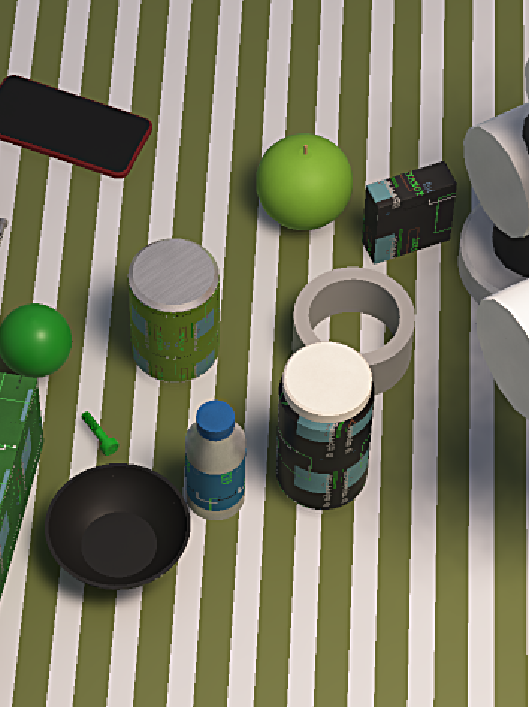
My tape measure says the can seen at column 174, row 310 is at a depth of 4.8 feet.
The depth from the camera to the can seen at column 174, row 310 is 4.8 feet.
